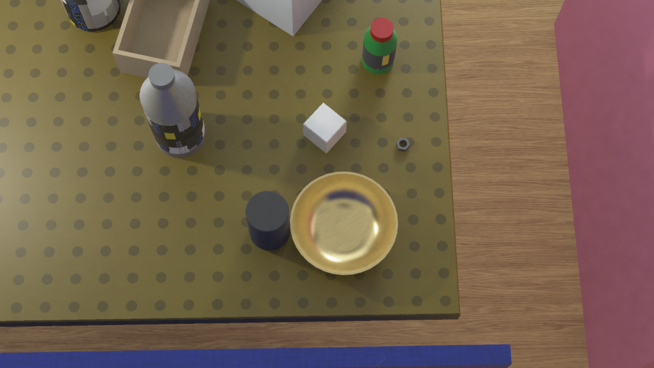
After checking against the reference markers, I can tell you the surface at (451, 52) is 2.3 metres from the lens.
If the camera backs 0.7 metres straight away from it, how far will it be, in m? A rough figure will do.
3 metres

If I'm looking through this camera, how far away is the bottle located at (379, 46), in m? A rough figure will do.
~1.4 metres

